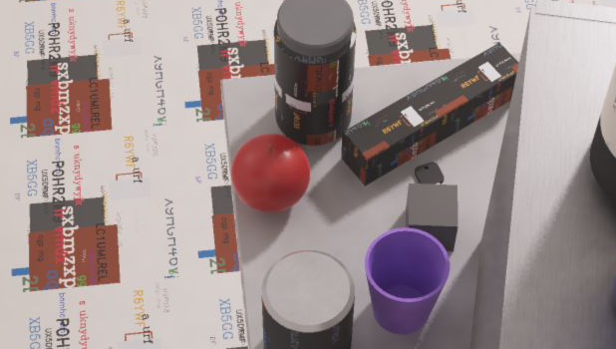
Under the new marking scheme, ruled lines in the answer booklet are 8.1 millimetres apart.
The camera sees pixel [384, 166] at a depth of 1324 millimetres.
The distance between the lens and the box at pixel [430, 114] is 1323 millimetres.
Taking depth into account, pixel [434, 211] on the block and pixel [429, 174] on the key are 76 millimetres apart.
